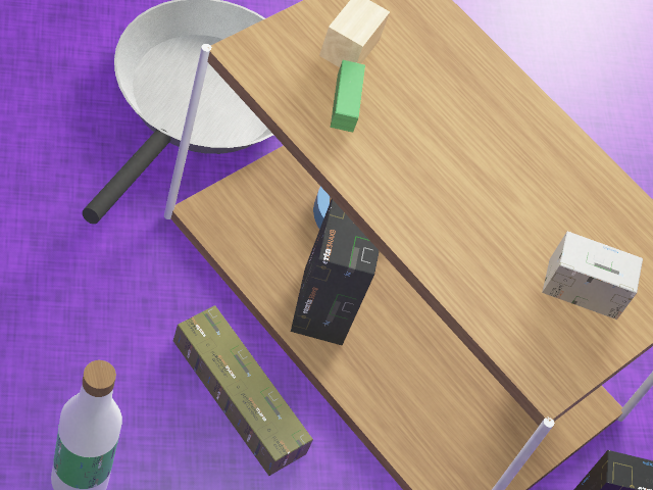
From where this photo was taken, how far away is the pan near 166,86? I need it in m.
1.87
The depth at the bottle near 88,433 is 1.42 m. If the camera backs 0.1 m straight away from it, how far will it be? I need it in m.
1.52
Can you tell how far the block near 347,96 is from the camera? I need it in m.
1.49
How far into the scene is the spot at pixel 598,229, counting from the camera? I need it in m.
1.5
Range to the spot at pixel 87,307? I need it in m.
1.67
